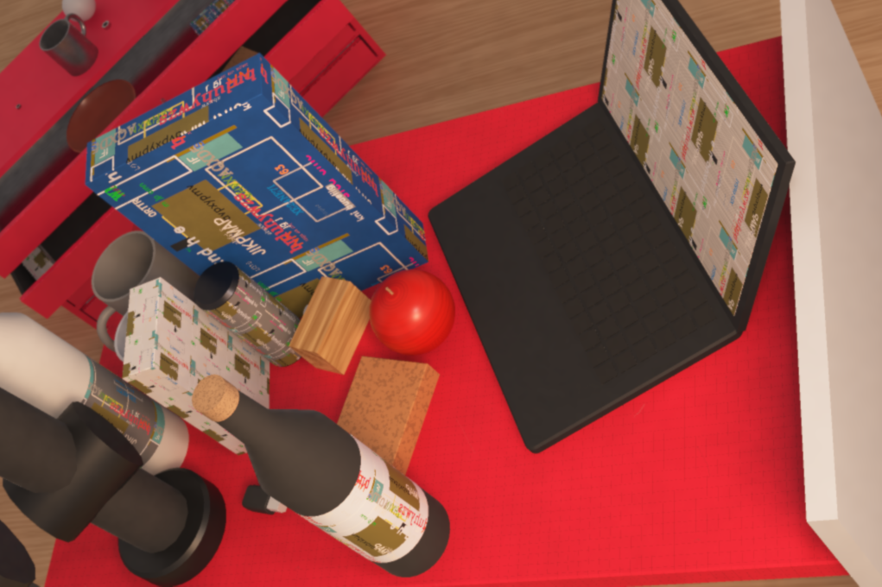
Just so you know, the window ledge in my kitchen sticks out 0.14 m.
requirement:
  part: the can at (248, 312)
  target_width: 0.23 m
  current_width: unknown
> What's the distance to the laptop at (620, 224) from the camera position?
1.21 m
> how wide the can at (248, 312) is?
0.05 m
